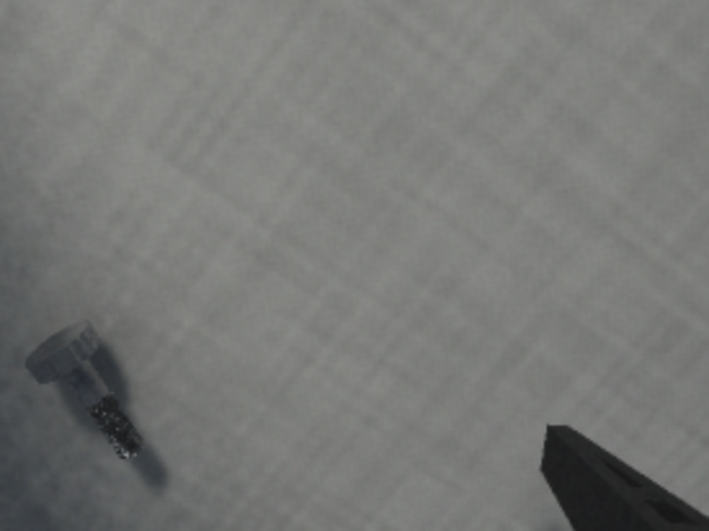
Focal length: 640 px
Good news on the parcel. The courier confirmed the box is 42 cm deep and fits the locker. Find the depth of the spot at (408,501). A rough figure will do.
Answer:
16 cm.
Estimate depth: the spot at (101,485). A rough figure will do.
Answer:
14 cm.
